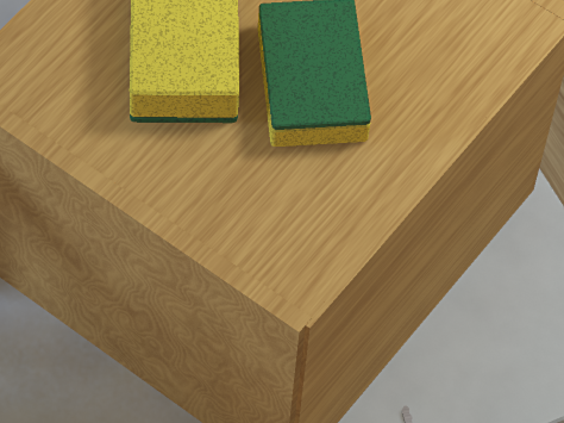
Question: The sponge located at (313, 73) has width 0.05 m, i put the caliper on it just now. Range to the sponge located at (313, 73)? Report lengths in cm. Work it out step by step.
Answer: Physical size ≈ 5.0 cm (from the question)
Endpoints: (263, 78), (363, 66)
Size in the image = √((363 - 263)² + (78 - 66)²) = 101 px
Focal length ≈ 2330 px
Distance from the camera = focal length × physical size / size in the image = 2330 × 5.0 / 101 = 115.3 cm
